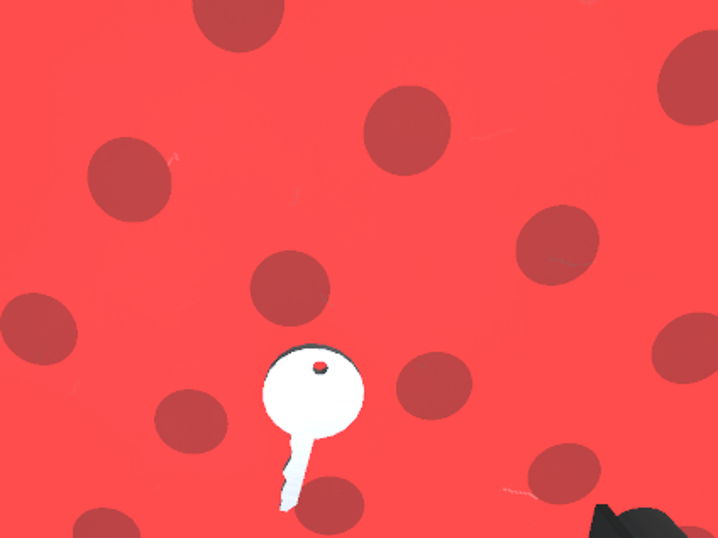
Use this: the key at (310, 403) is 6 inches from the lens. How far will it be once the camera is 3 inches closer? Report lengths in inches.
It works out to 3 inches.
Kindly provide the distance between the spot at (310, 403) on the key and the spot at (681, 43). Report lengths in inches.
Measured in 3D, the distance from the spot at (310, 403) on the key to the spot at (681, 43) is 5 inches.
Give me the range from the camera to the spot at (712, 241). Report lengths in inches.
Seen from the camera, the spot at (712, 241) lies at a depth of 6 inches.
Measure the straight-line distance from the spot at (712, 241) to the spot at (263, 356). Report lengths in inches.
The 3D distance between the spot at (712, 241) and the spot at (263, 356) comes to 5 inches.
